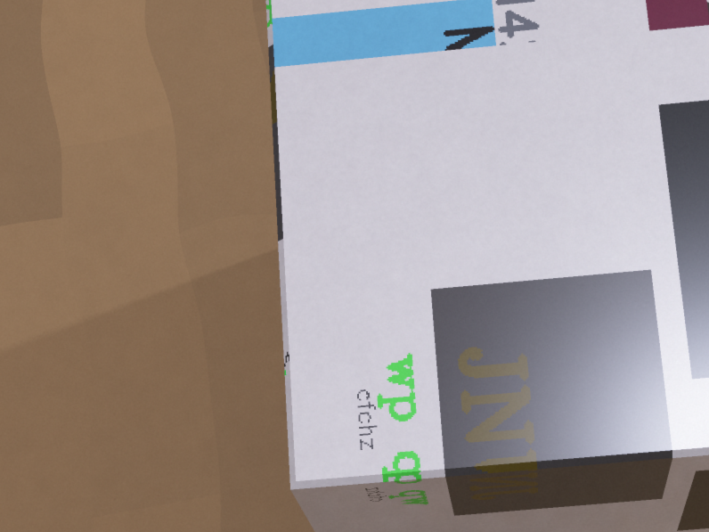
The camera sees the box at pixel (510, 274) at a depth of 23.5 centimetres.
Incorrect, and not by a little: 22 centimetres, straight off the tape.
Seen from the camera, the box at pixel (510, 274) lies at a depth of 22 centimetres.
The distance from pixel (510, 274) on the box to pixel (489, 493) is 2.6 centimetres.
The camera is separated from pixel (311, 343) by 22 centimetres.
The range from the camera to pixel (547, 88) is 22.8 centimetres.
